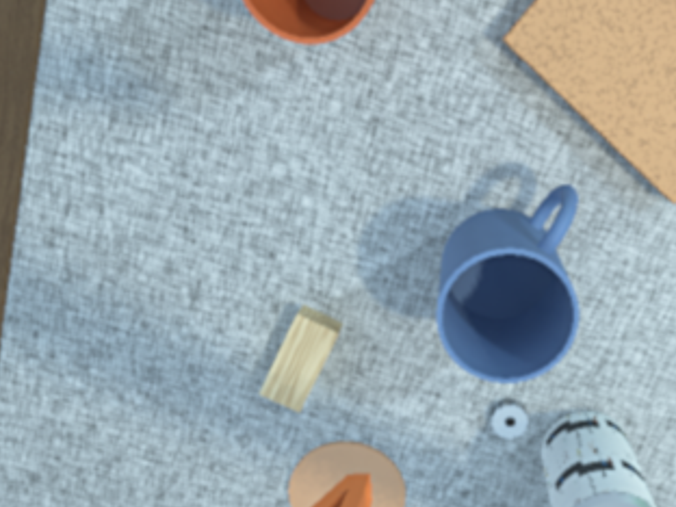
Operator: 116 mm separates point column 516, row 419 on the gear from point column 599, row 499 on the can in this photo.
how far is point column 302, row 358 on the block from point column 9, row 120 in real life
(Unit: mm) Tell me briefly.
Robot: 886 mm
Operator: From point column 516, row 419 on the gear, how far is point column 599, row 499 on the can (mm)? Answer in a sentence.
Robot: The stated value is 116 mm.
